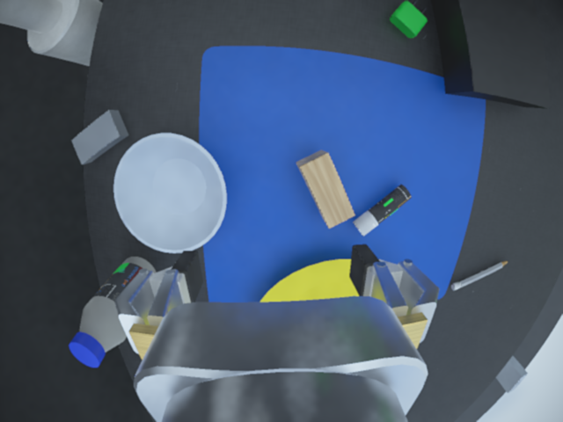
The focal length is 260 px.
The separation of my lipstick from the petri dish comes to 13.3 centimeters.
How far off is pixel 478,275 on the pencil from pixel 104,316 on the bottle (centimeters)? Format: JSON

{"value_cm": 45.9}

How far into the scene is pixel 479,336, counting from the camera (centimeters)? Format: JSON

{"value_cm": 36.1}

